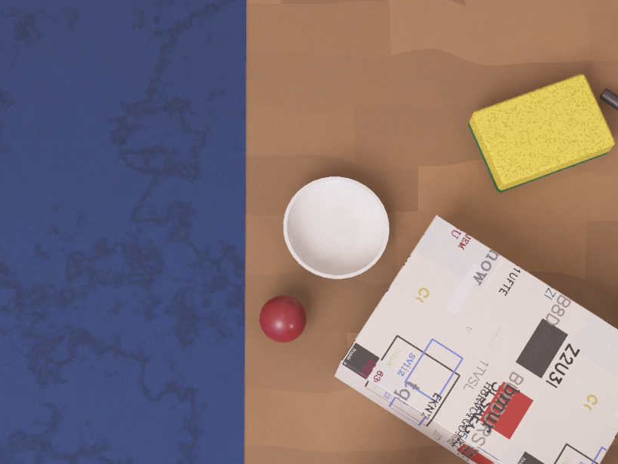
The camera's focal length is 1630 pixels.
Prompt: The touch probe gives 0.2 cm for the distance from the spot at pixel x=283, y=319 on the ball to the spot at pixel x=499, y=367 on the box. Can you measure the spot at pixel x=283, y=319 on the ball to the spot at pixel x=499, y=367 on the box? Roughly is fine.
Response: It looks closer to 0.2 metres, so I'd double-check that 0.2 cm.

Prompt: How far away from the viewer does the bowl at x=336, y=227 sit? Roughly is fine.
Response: Approx. 1.4 metres.

